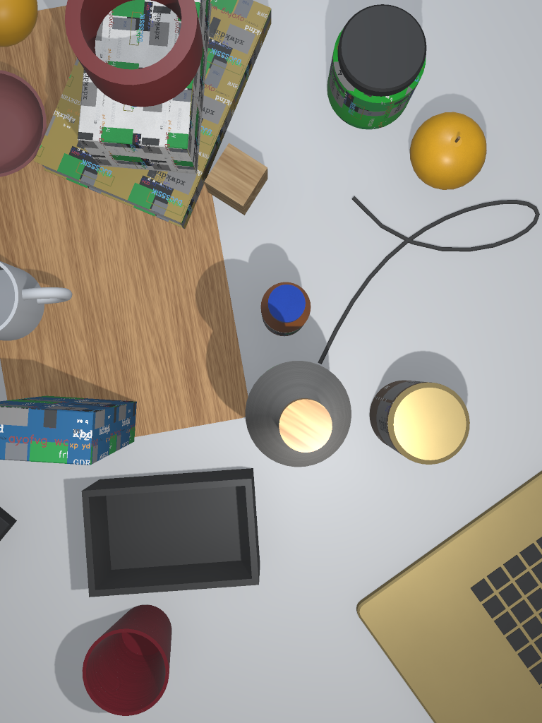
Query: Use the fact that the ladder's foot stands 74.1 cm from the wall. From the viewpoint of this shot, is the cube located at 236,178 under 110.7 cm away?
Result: Yes
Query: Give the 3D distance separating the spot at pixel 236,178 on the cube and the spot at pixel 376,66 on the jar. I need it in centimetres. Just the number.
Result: 15.4
